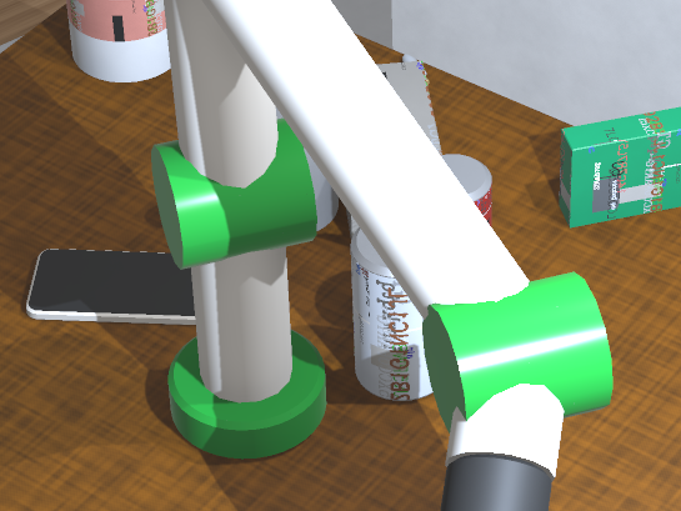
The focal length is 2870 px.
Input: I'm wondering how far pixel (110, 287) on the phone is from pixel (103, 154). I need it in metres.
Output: Straight line: 0.16 m.
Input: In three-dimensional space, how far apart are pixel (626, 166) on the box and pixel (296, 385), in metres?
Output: About 0.31 m apart.
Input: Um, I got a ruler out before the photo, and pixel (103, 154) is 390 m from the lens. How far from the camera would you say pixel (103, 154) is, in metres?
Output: 390 m can't be right. It looks like about 2.18 m.
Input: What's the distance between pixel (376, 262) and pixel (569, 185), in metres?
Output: It comes to 0.24 m.
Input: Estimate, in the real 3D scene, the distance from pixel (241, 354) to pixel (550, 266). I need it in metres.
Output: Straight line: 0.28 m.
